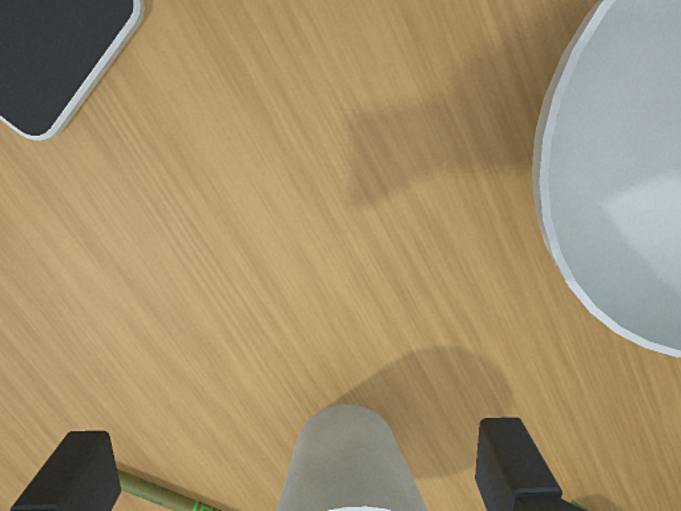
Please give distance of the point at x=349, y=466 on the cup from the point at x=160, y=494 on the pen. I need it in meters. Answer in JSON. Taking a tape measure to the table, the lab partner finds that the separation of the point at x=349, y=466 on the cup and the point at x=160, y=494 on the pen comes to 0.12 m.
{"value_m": 0.12}

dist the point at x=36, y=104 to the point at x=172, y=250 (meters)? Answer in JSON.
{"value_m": 0.078}

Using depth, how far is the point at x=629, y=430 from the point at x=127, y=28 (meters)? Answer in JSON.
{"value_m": 0.308}

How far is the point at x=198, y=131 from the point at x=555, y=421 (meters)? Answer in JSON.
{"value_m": 0.23}

